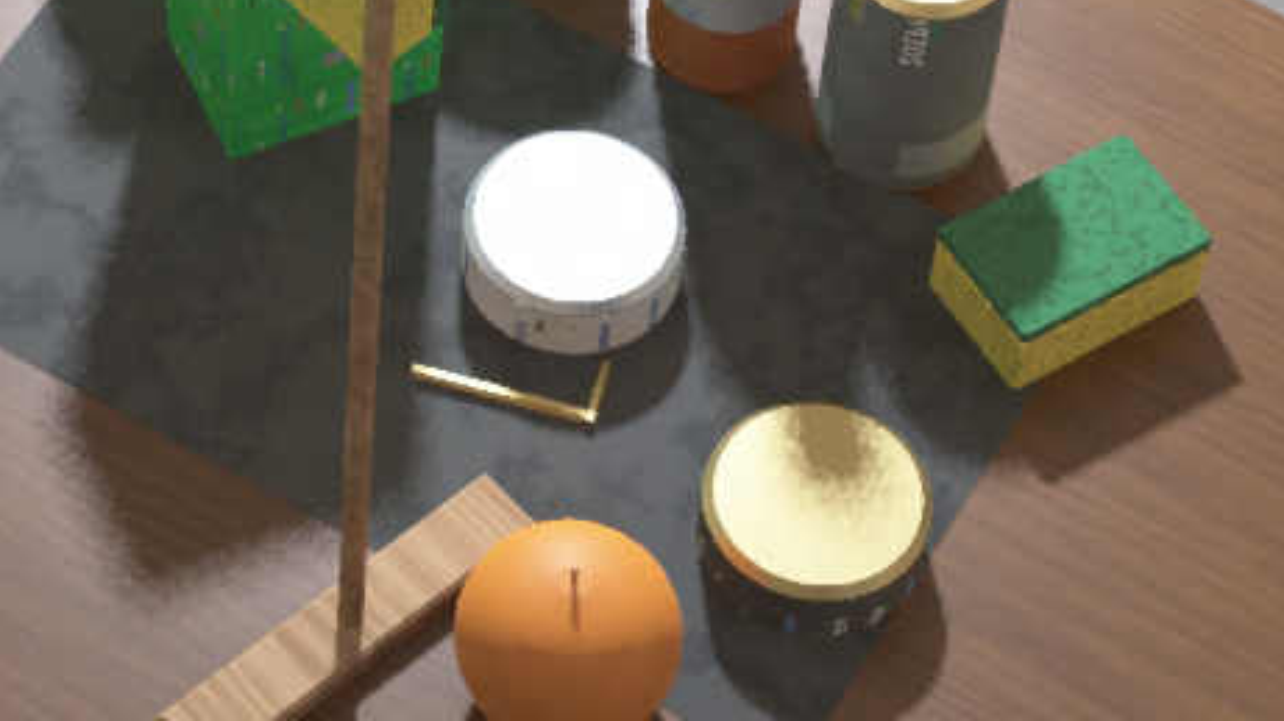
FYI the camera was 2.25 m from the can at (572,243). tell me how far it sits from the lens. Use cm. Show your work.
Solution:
Distance = 225.0 cm, as given
There's nothing to calculate: the depth is 225.0 cm.
